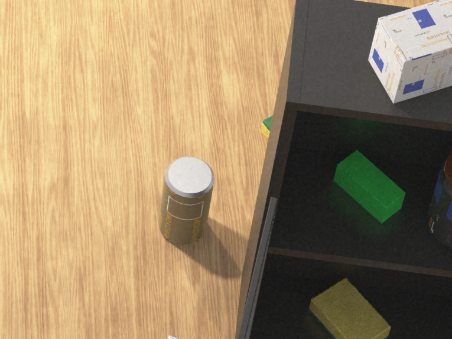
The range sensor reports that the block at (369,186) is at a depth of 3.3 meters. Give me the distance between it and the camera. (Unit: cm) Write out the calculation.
Distance = 330.0 cm (from the question)
There's nothing to calculate: the depth is 330.0 cm.
